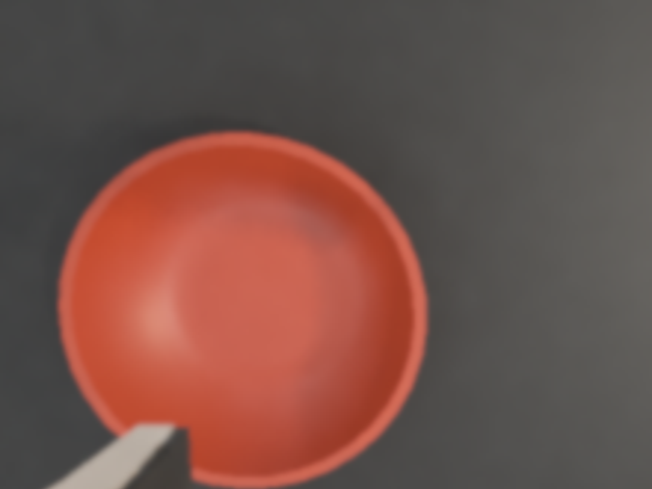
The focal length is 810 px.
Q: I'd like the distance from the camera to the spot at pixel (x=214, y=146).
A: 22.2 centimetres.
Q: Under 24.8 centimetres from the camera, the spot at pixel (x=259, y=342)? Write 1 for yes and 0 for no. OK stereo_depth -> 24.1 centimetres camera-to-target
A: 1
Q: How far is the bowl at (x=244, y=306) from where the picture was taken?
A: 24 centimetres.
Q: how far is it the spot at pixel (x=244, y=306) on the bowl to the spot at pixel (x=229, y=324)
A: 0.7 centimetres.
